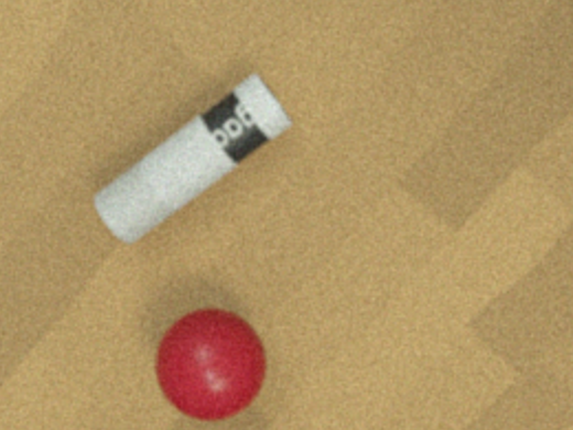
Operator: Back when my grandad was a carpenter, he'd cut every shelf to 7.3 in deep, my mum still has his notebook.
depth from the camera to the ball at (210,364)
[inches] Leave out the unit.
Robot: 11.2
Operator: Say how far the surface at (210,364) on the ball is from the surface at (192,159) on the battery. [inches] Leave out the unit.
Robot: 2.7
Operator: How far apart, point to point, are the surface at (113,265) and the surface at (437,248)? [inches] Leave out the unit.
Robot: 4.7
